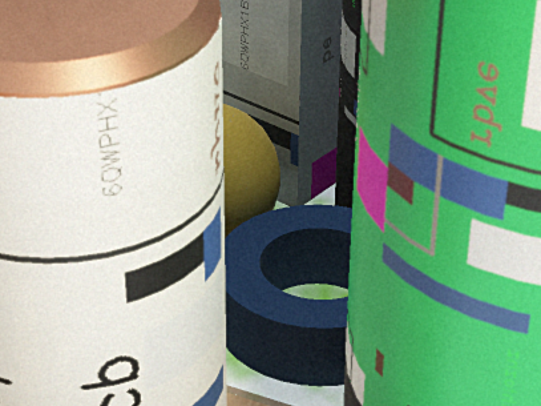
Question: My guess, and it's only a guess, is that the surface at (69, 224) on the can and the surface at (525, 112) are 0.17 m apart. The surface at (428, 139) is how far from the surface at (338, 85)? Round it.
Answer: 0.18 m

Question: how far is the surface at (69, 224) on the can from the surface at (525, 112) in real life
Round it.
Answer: 0.09 m

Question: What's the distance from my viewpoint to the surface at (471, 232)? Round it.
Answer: 0.25 m

